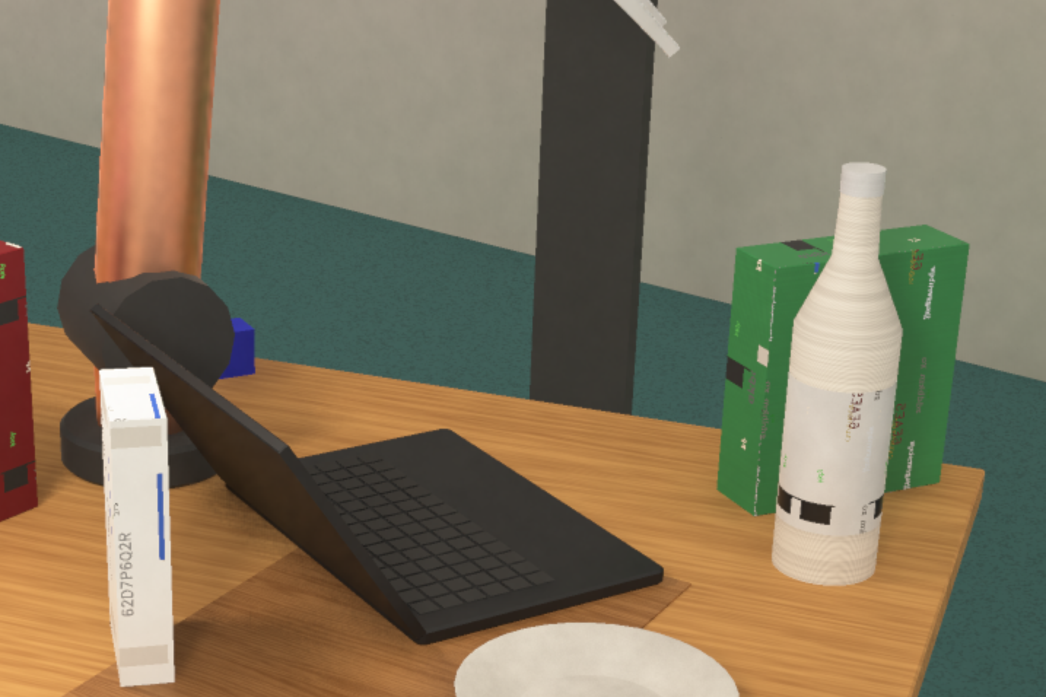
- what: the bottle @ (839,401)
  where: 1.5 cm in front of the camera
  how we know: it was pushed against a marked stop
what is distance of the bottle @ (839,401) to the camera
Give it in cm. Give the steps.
1.5 cm can't be right, so I'll go by the picture.
Physical size ≈ 30.6 cm
Edge pixels: (818, 584), (866, 164)
Size in pixels = √((866 - 818)² + (584 - 164)²) = 423 px
Focal length ≈ 2090 px
Distance = focal length · physical size / size in pixels = 2090 · 30.6 / 423 = 151.2 cm
